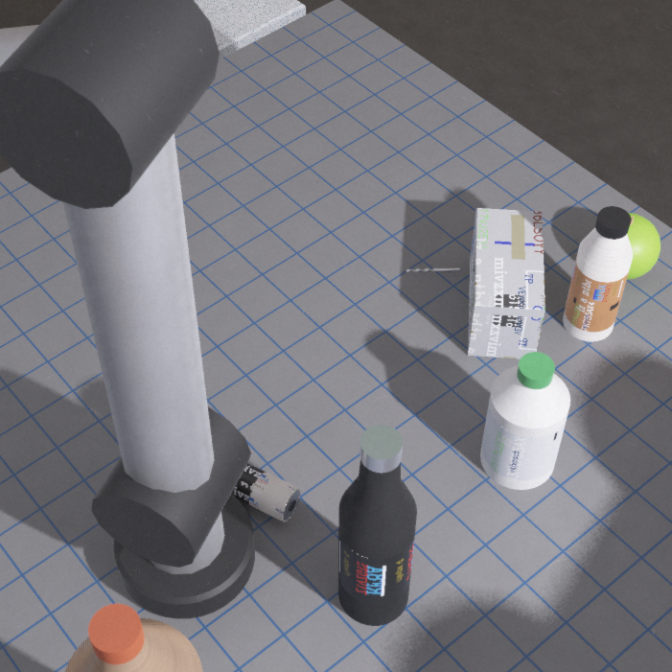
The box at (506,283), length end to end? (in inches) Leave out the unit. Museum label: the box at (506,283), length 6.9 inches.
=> 6.9
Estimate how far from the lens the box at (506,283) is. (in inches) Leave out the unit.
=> 53
